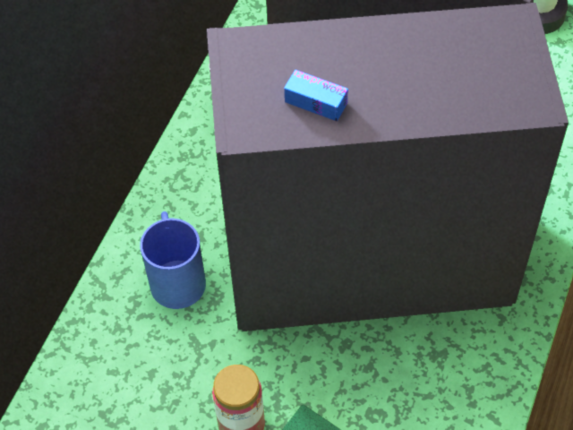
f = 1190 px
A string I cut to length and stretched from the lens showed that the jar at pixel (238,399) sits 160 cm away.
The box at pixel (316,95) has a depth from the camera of 143 cm.
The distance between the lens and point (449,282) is 174 cm.
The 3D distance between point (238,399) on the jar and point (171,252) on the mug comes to 33 cm.
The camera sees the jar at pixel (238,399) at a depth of 160 cm.
